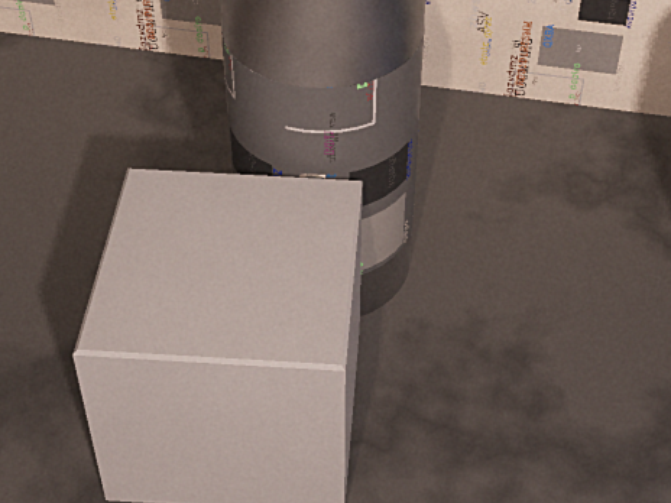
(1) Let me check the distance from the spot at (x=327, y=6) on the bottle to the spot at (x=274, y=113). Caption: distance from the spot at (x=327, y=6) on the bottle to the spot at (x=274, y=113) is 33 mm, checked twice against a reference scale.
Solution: 33 mm.
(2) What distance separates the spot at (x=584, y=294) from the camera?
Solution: 346 mm.
